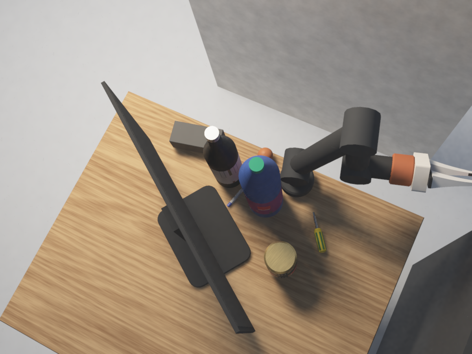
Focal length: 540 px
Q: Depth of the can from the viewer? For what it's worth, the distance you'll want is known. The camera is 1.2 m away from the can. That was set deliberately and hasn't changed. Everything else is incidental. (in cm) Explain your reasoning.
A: Distance from the camera ≈ 120.0 cm (as stated)
So the depth is 120.0 cm.
